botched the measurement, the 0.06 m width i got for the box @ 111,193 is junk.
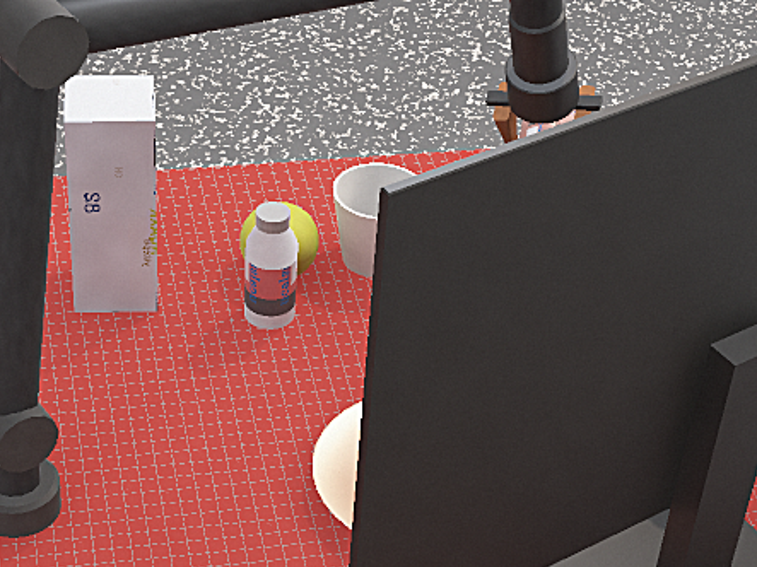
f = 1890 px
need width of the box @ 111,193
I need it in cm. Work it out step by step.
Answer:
Depth ~ 161.1 cm
Edge pixels: (68, 195), (156, 193)
Apparent size = sqrt((156 - 68)**2 + (195 - 193)**2) = 88 px
Actual size = depth * apparent size / focal length = 161.1 * 88 / 1890 = 7.5 cm
